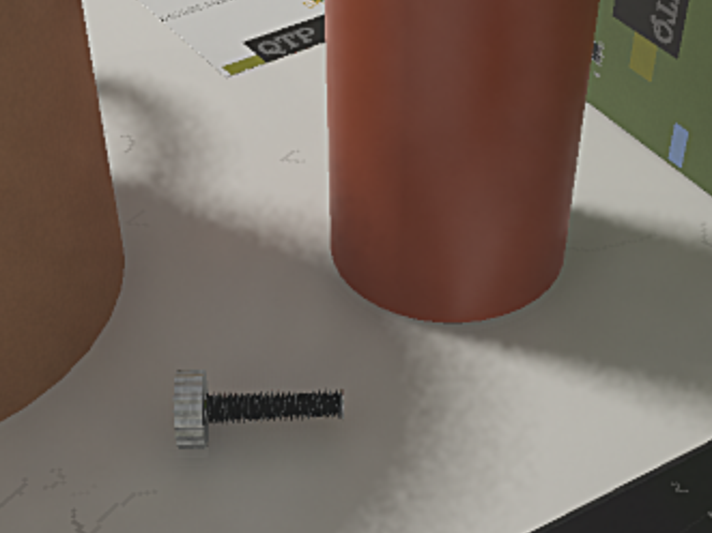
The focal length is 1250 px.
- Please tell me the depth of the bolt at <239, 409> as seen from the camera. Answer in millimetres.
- 186 mm
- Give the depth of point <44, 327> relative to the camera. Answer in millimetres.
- 192 mm
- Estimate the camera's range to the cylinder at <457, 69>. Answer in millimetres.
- 178 mm
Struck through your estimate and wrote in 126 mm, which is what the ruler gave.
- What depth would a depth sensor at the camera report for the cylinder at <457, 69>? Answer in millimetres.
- 126 mm
